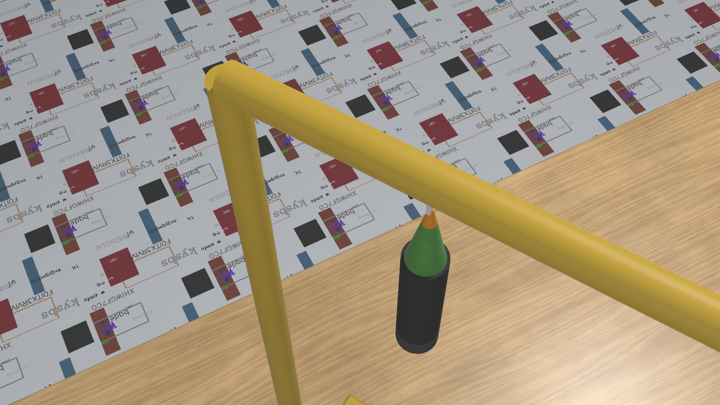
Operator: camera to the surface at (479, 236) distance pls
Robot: About 77 centimetres.
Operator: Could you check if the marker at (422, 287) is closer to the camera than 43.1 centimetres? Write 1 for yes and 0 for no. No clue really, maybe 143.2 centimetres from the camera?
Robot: 1.
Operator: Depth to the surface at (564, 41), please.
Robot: About 201.3 centimetres.
